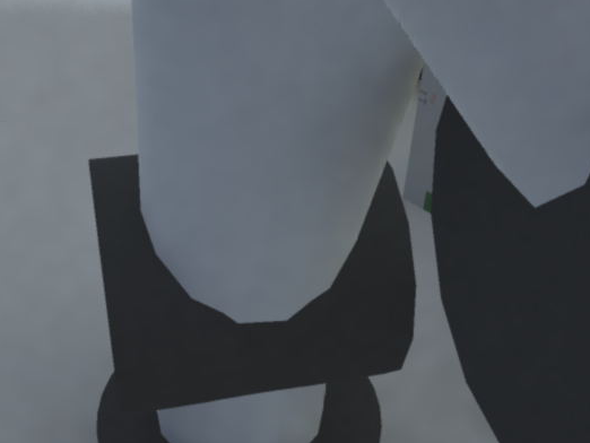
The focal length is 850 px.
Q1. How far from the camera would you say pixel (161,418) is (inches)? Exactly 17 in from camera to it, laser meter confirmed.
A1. 17 in from the camera.

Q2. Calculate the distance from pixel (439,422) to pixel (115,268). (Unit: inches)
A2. It comes to 10.3 in.

